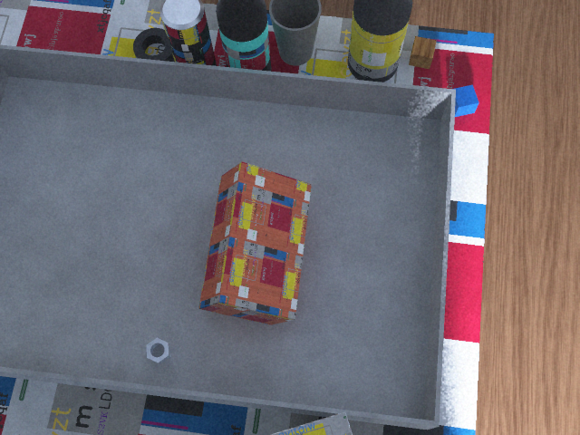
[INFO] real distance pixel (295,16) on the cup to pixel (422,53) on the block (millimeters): 176
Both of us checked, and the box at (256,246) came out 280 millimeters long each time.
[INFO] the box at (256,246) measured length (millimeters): 280
